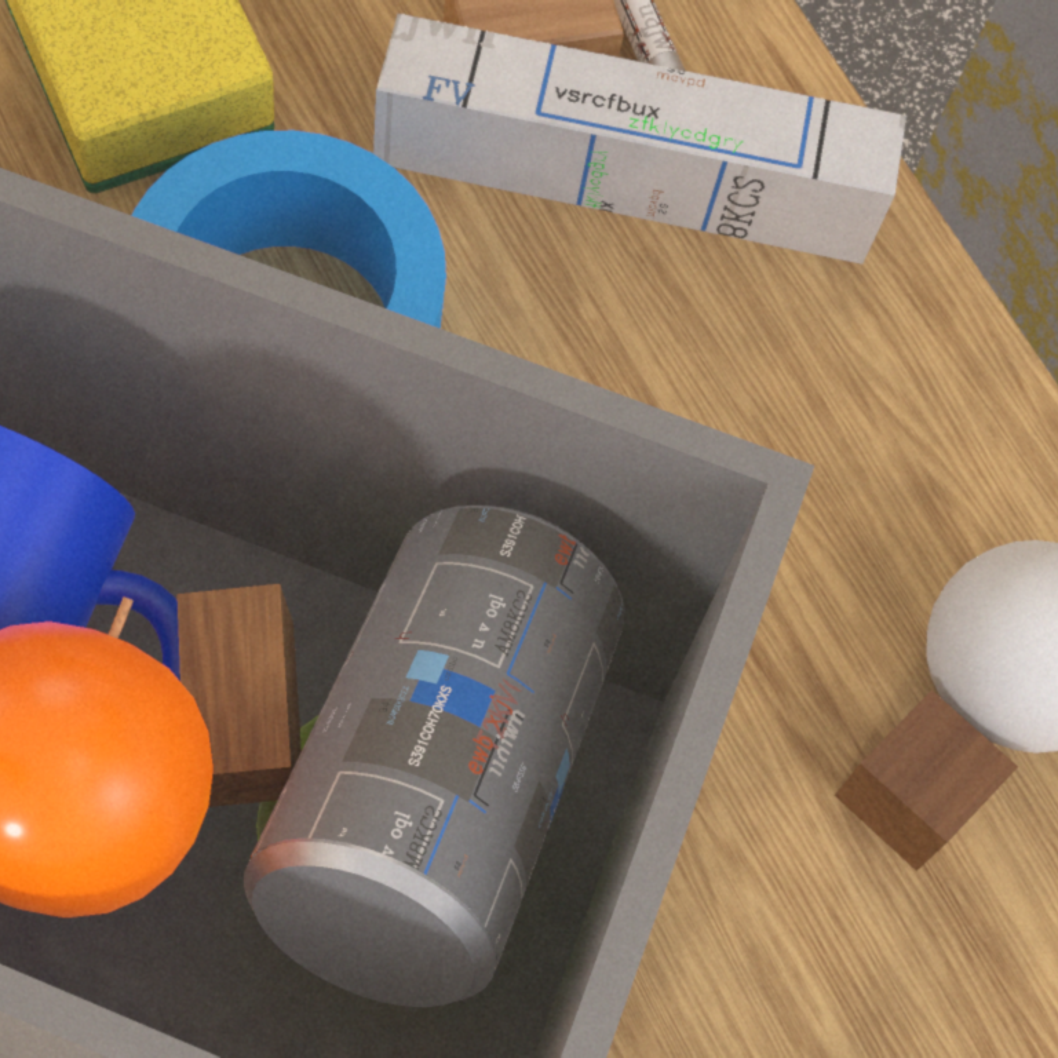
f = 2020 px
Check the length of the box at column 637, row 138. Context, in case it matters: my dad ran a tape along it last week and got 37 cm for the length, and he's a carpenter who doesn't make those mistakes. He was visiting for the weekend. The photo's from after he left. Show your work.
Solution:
True size ≈ 37.0 cm (your figure)
Answer: 37.0 cm
